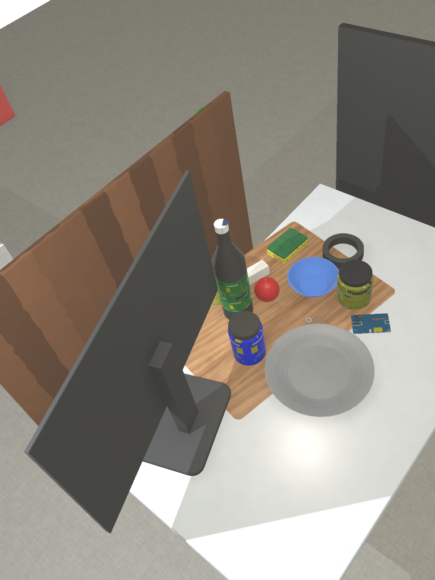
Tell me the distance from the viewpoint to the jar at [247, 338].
Roughly 1.197 meters.
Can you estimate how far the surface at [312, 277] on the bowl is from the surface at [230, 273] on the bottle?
Roughly 0.286 meters.
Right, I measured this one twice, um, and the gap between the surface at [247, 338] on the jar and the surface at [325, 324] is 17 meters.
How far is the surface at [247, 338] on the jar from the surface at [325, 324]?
That 17 meters doesn't fit this picture. I'd estimate 0.215 meters.
